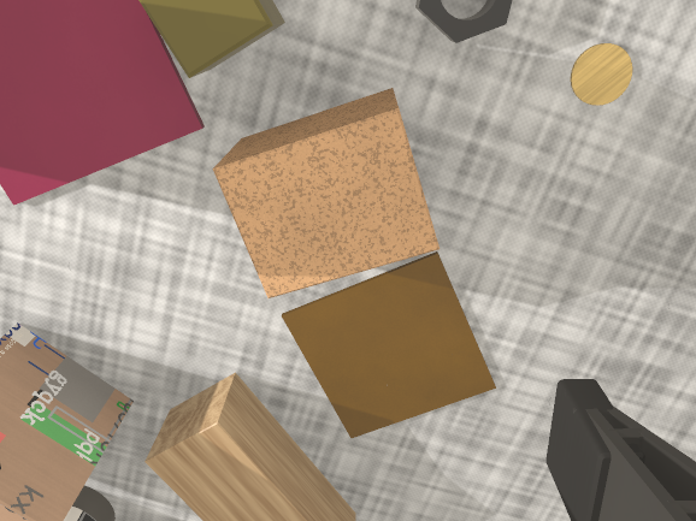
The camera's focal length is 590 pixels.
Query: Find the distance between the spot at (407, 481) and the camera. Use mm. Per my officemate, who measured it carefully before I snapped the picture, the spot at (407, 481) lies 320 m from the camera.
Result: About 321 mm, going by the photo. Is 320 m a typo?
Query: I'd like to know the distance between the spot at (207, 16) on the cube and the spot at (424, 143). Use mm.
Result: approx. 99 mm
